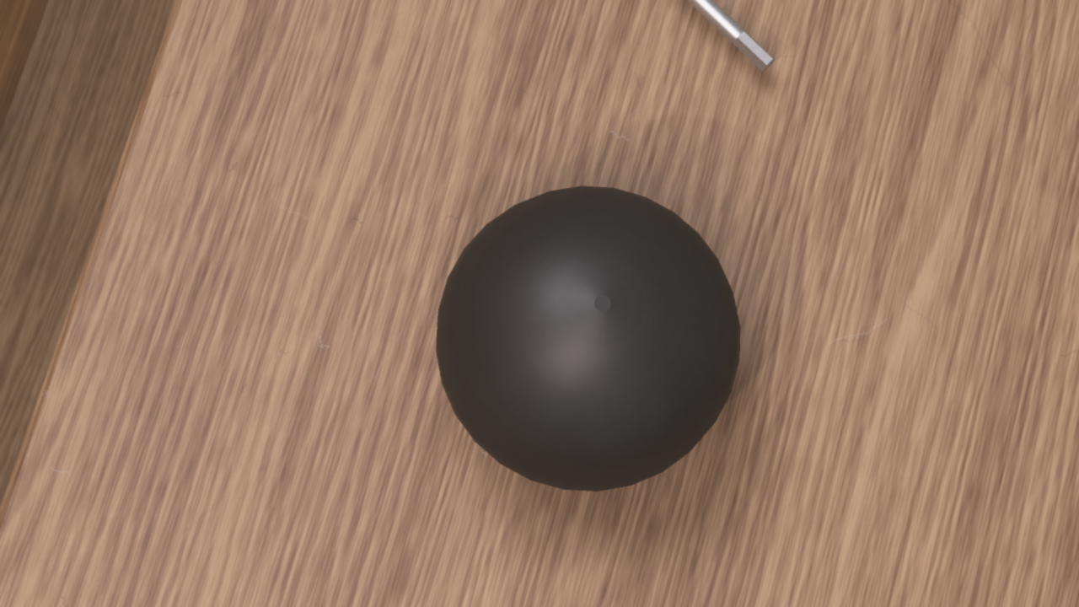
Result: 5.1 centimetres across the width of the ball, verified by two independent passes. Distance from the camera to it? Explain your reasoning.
Physical size = 5.1 cm (as stated)
Opposite edges: (447, 397), (726, 280)
Size in the image = √((726 - 447)² + (397 - 280)²) = 303 px
Focal length ≈ 2140 px
Depth = focal length × physical size / size in the image = 2140 × 5.1 / 303 = 36.0 cm
